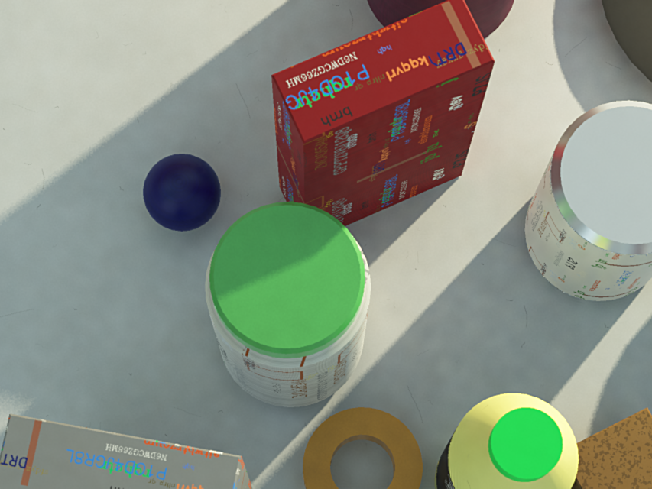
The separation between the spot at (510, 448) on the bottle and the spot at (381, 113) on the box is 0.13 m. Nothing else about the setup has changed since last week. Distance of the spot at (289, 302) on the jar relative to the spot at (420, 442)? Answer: 0.139 m
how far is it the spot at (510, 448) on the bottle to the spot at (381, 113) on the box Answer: 0.13 m
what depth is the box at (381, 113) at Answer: 0.641 m
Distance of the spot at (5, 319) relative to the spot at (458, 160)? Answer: 0.211 m
